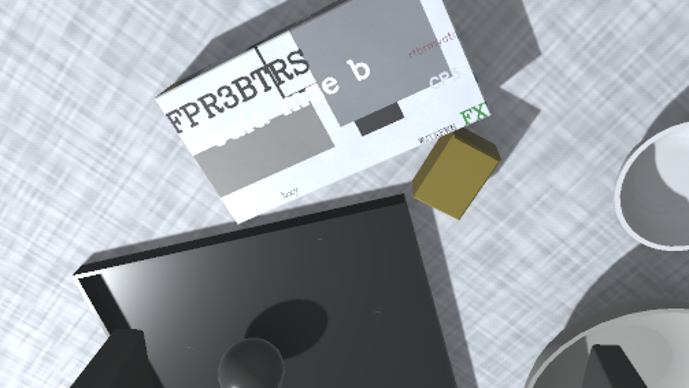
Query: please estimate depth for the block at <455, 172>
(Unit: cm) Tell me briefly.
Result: The block at <455, 172> sits about 30.9 cm away.
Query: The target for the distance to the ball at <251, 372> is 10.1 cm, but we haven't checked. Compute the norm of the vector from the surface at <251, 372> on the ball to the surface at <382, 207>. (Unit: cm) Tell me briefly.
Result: Roughly 13.5 cm.
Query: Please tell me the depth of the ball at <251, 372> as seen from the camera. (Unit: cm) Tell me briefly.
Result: The depth is 36.6 cm.
